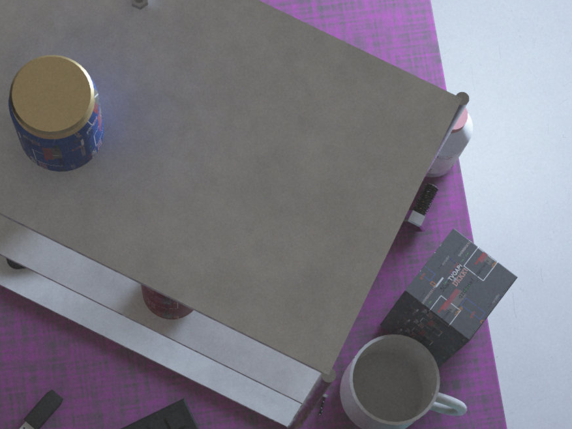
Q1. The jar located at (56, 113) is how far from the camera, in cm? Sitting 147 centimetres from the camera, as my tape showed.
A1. 147 centimeters

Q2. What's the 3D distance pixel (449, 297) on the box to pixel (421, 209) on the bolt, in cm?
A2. 27.7 centimeters

